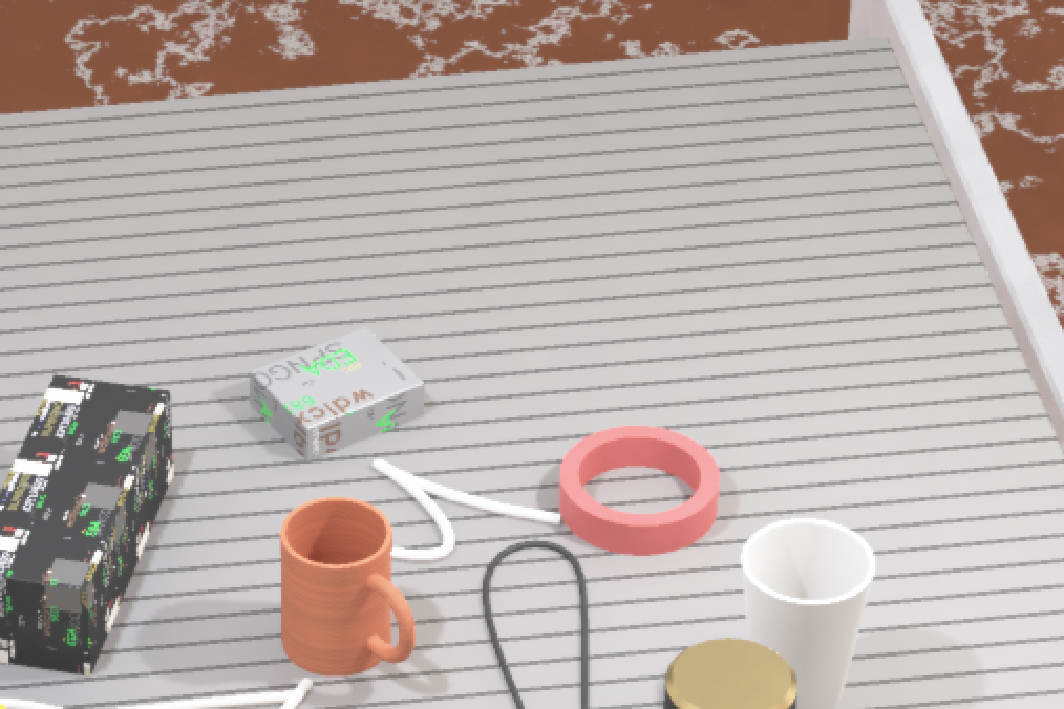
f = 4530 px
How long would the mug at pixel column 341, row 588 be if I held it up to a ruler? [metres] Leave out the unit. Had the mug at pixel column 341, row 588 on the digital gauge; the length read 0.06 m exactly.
0.06
